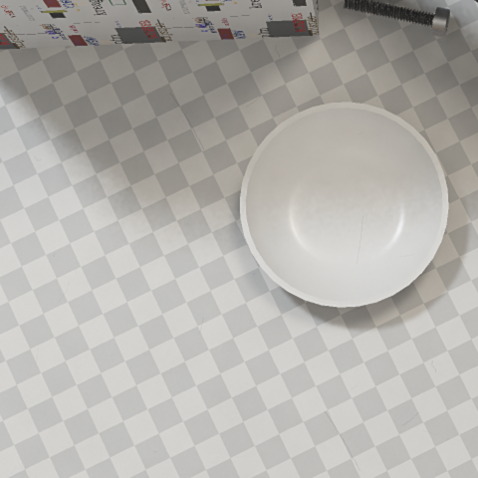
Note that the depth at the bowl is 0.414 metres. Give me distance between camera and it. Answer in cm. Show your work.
Depth = 41.4 cm, as given
Answer: 41.4 cm
